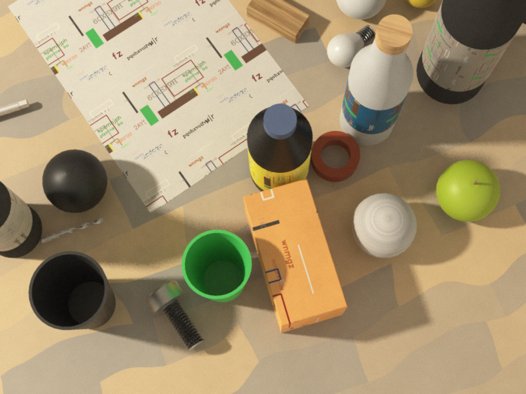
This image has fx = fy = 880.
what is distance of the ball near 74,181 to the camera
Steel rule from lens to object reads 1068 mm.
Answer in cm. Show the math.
Distance from the camera: about 106.8 cm (your figure)
Answer: 106.8 cm
